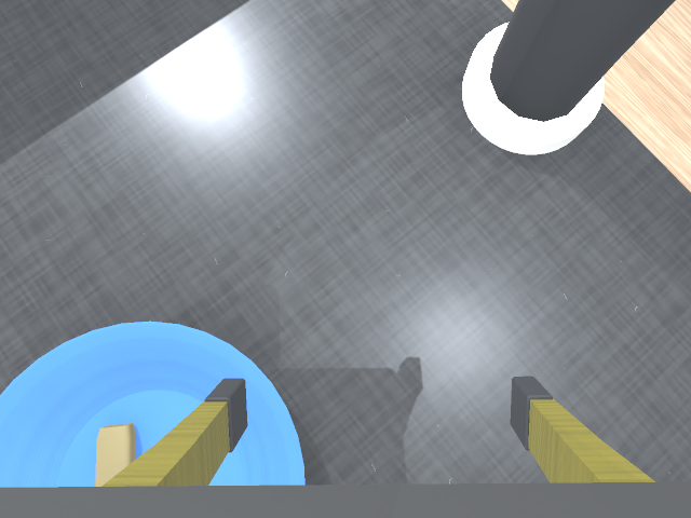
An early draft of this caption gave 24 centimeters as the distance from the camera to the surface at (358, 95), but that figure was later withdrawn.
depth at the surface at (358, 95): 28 centimeters.
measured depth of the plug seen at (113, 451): 23 centimeters.
